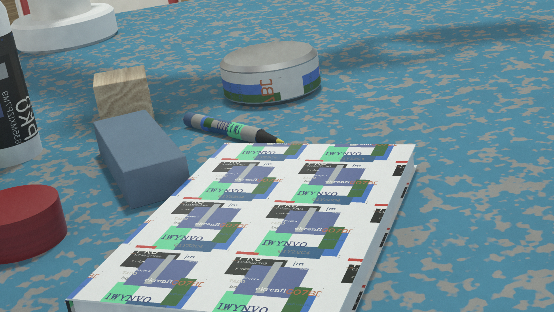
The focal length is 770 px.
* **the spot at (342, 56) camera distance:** 752 millimetres
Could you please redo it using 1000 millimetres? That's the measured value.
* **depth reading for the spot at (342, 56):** 1000 millimetres
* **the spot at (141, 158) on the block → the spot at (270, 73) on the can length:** 226 millimetres
